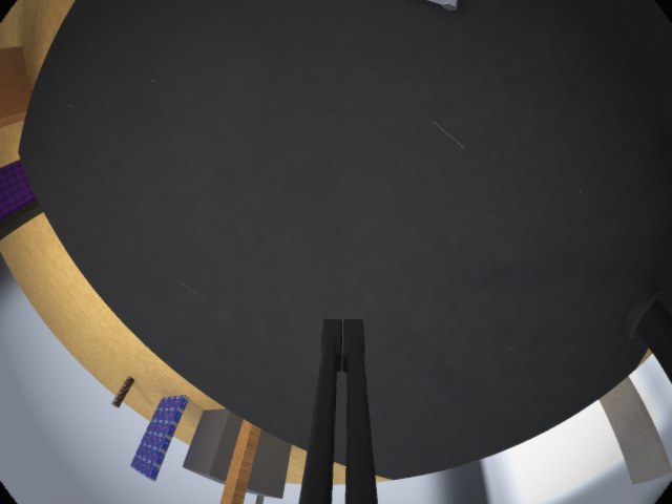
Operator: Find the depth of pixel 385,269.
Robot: 157 mm.
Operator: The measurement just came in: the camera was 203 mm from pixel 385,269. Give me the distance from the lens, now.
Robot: 203 mm.
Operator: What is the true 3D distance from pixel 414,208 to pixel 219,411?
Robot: I get 2844 mm.
